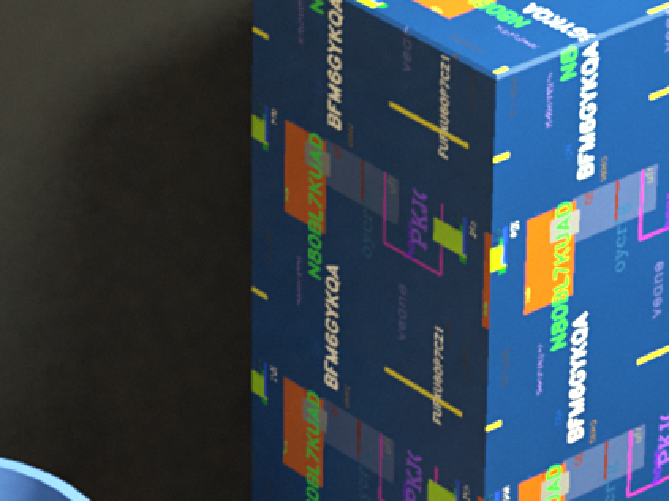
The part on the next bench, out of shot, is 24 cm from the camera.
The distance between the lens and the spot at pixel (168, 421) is 107 cm.
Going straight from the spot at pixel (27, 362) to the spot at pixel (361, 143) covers 12 cm.
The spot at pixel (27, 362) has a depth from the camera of 105 cm.
